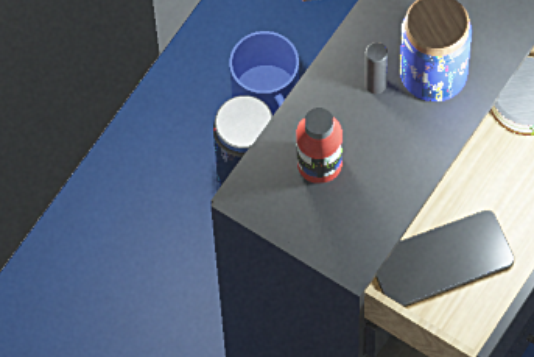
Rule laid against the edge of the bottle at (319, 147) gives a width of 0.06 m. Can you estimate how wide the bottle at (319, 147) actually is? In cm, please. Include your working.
Actual size = 6.0 cm (your figure)
Answer: 6.0 cm
